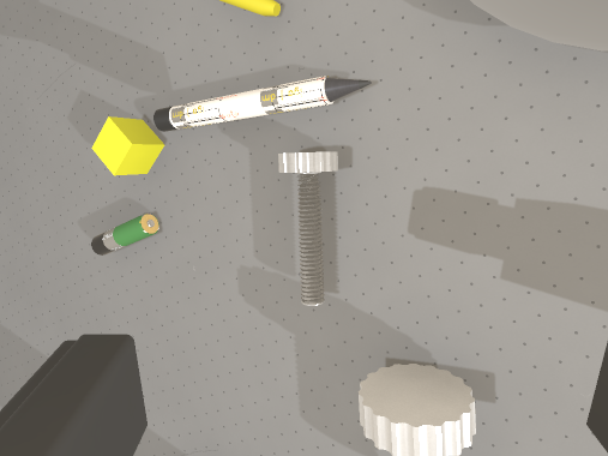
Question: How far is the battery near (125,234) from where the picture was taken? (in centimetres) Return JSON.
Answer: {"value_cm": 25.9}

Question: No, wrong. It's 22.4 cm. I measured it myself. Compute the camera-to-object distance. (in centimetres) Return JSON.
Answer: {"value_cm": 22.4}

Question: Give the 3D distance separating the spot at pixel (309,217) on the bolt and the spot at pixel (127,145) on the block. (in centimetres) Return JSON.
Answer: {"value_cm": 10.3}

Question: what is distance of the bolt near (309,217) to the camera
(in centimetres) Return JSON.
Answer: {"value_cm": 16.8}

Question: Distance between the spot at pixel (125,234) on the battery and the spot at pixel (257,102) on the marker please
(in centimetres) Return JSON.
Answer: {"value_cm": 10.8}

